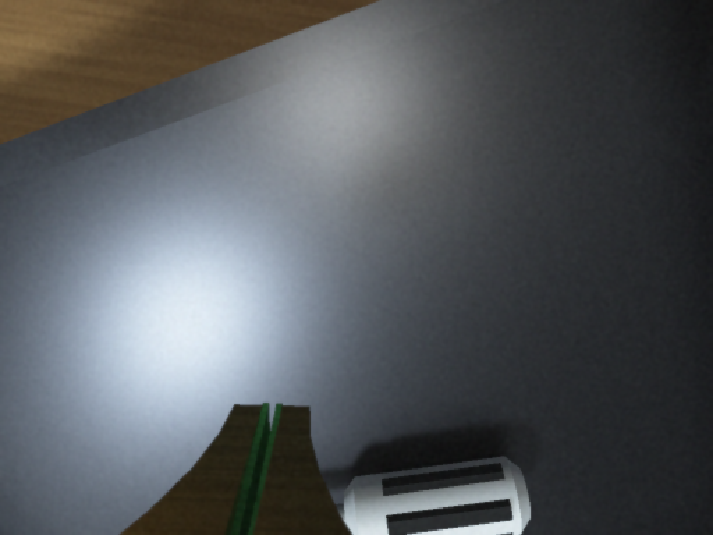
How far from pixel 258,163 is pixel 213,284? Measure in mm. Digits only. 30
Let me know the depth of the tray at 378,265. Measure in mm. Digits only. 136
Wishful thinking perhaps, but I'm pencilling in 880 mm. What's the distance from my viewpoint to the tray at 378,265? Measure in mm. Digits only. 136
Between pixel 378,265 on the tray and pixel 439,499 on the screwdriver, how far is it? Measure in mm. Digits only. 57
